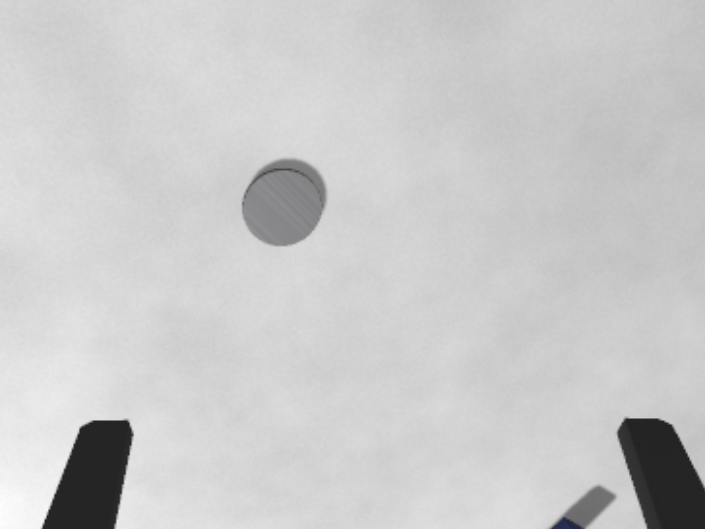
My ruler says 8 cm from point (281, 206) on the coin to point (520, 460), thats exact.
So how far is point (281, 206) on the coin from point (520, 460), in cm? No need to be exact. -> 8
